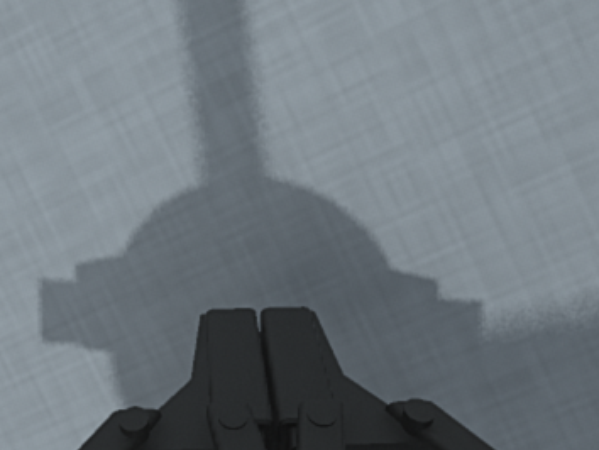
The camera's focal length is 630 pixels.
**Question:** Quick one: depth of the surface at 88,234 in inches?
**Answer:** 5.6 inches

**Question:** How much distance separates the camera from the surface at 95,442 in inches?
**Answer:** 3.6 inches

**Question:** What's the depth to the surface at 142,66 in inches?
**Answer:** 5.4 inches

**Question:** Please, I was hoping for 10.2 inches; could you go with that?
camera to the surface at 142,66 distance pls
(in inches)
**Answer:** 5.4 inches

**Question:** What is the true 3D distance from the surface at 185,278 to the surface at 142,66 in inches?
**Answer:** 2 inches

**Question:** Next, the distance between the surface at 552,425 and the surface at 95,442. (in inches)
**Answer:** 4.2 inches

